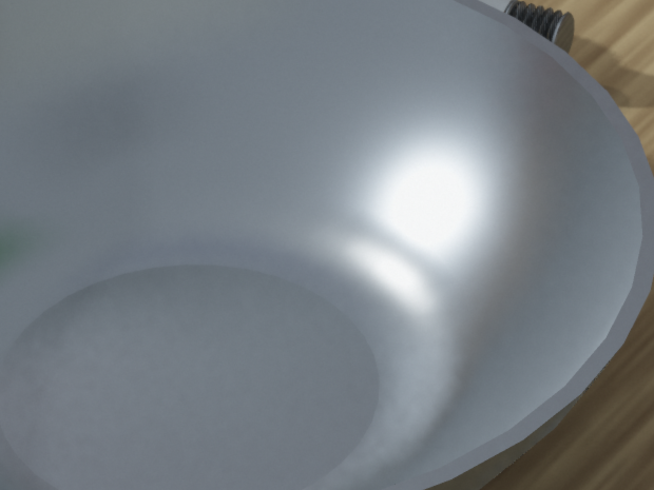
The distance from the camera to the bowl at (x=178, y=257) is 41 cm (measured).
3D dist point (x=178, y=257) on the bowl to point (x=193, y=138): 1.9 cm
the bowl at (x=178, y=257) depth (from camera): 41 cm
